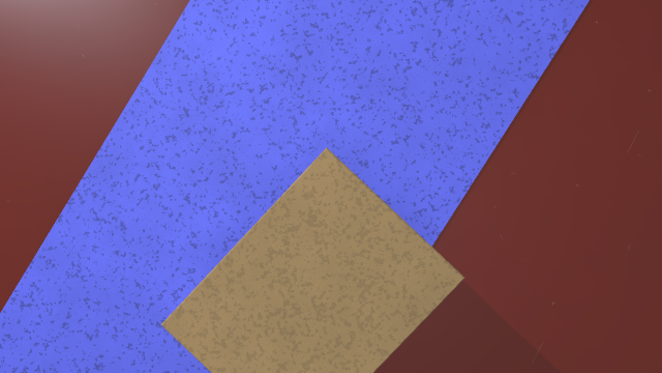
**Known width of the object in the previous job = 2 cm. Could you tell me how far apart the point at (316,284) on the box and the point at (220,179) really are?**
13.6 cm.

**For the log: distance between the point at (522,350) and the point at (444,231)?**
11.7 cm.

